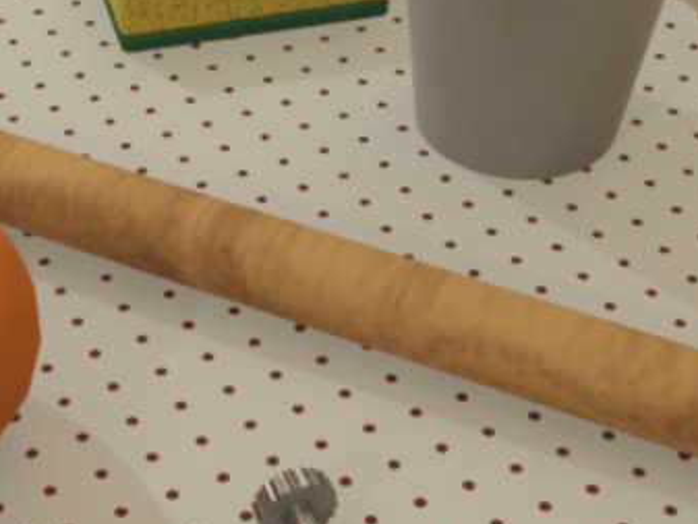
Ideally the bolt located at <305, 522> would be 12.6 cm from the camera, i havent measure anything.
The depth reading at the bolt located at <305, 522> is 37.4 cm.
